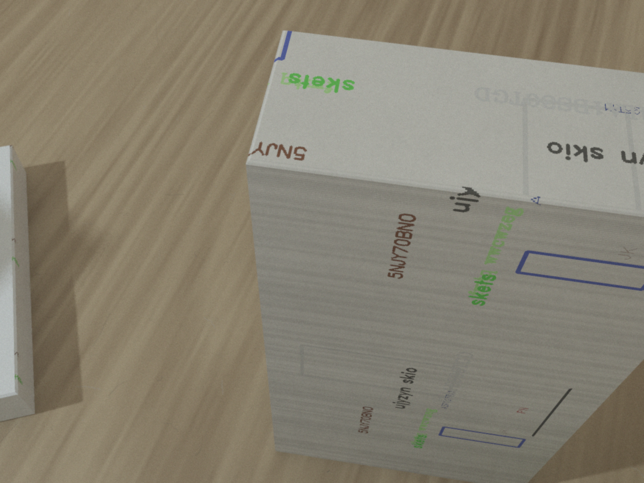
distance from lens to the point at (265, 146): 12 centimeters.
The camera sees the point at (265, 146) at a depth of 12 centimeters.
